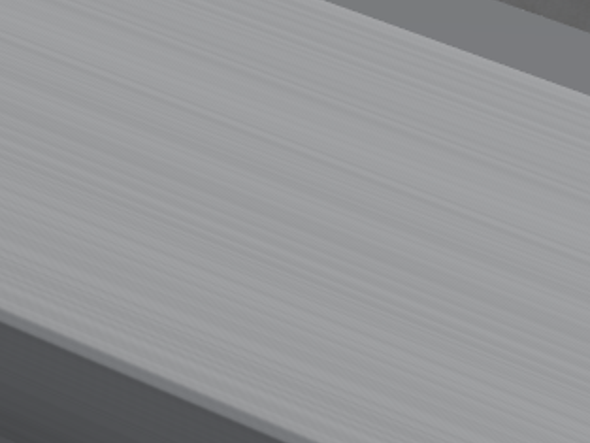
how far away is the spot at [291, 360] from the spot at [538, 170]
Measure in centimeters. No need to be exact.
My estimate is 12 cm.

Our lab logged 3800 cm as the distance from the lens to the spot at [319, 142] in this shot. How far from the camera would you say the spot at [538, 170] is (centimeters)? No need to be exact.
It's roughly 57 cm from the lens.

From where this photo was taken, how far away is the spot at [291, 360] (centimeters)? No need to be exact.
It's about 68 cm away.

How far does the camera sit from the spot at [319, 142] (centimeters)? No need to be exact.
I think there's been a mix-up: it looks like 61 cm, not 3800 cm.

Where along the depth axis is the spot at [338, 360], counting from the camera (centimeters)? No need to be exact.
67 cm from the camera.

